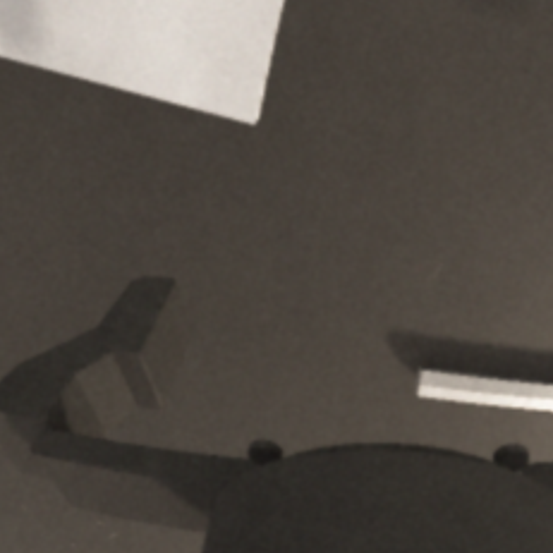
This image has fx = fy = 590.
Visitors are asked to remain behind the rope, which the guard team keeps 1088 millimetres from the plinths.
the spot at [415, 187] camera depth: 145 millimetres
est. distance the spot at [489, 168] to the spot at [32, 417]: 117 millimetres
